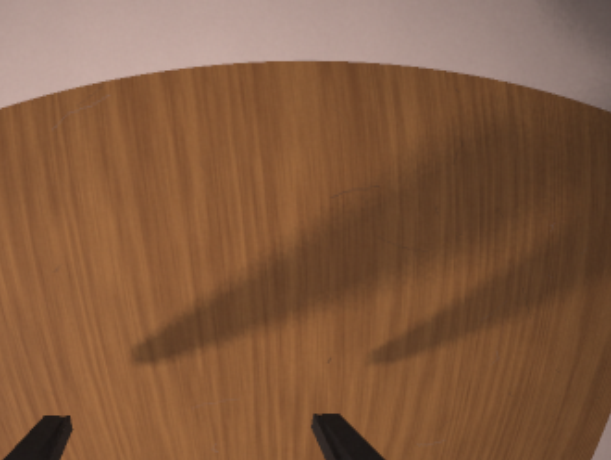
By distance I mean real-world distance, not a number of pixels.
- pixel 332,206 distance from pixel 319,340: 41 mm
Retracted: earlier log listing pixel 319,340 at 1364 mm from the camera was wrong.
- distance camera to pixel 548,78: 133 mm
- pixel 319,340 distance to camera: 120 mm
